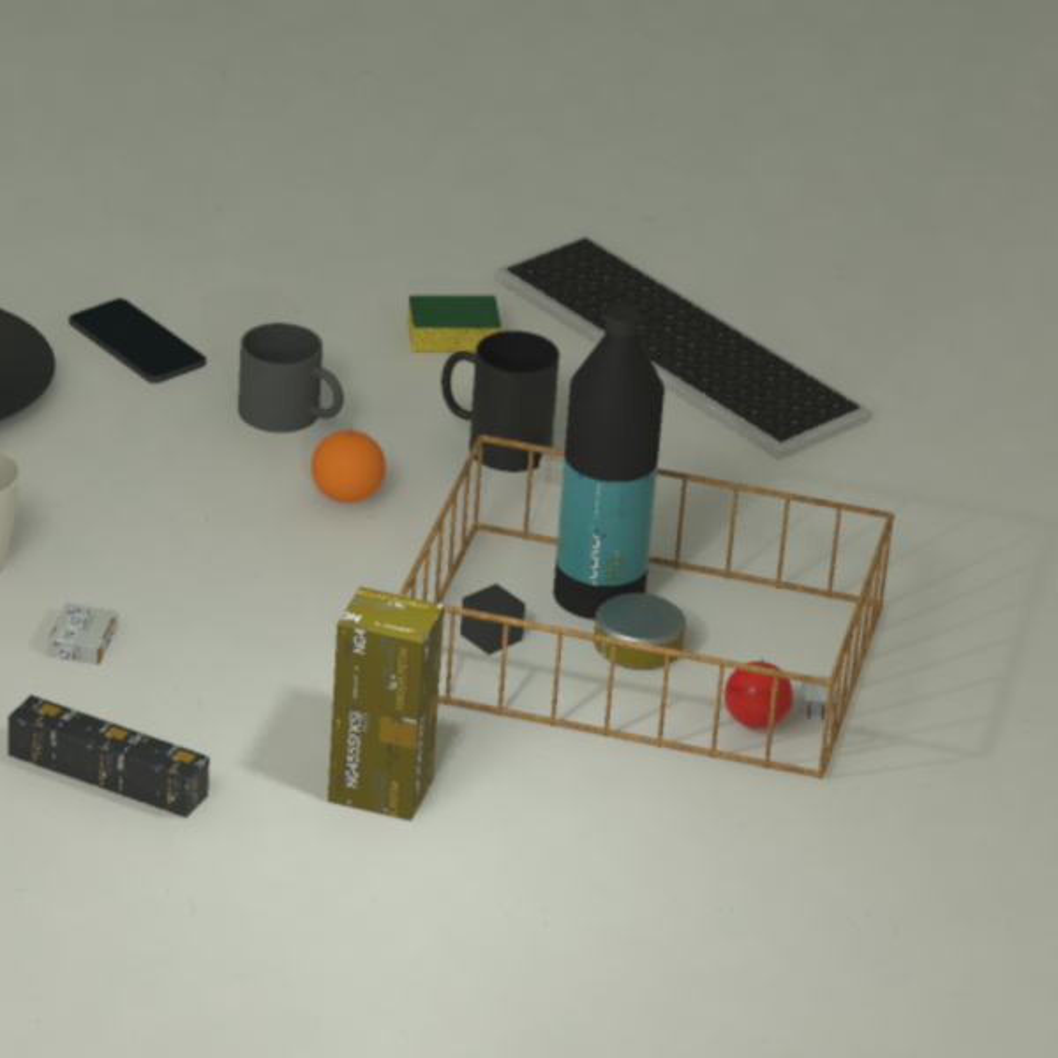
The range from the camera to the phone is 5.02 metres.
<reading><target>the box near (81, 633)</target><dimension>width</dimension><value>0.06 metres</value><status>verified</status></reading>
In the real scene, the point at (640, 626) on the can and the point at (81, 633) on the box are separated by 0.56 metres, point to point.
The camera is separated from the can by 4.95 metres.
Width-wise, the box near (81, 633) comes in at 0.06 metres.
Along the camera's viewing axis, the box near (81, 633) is 4.9 metres out.
